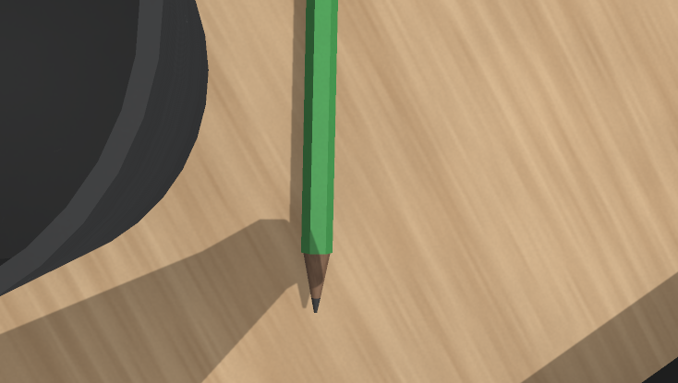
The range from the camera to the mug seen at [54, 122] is 166 mm.
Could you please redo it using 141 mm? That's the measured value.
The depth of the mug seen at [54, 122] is 141 mm.
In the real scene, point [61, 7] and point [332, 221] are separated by 65 mm, point to point.
